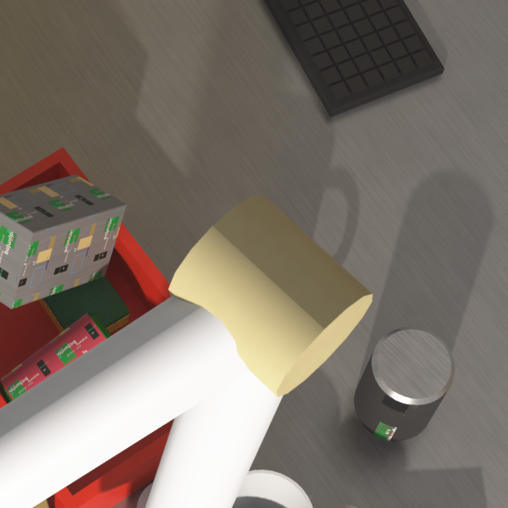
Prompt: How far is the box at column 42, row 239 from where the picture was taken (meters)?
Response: About 1.5 m

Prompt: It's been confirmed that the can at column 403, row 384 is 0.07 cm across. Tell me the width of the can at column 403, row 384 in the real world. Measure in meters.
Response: 0.07 cm can't be right. It looks like about 0.07 m.

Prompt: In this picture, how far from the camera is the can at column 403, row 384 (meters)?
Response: About 1.52 m

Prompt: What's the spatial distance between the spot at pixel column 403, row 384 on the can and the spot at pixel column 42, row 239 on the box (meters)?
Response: About 0.34 m

